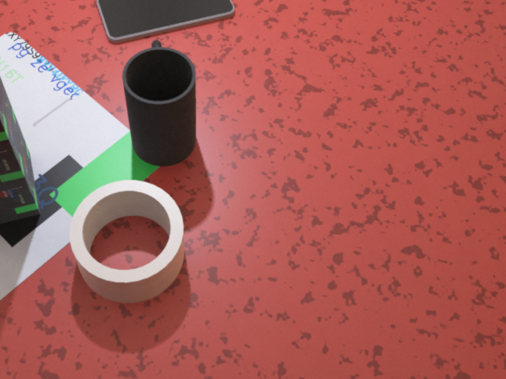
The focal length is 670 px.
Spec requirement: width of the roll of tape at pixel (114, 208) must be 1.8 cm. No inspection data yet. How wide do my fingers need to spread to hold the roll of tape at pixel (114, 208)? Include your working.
Distance: about 56.9 cm
Edges: (75, 259), (182, 223)
Apparent span = sqrt((182 - 75)^2 + (259 - 223)^2) = 113 px
Real span = distance * apparent span / focal length = 56.9 * 113 / 670 = 9.6 cm
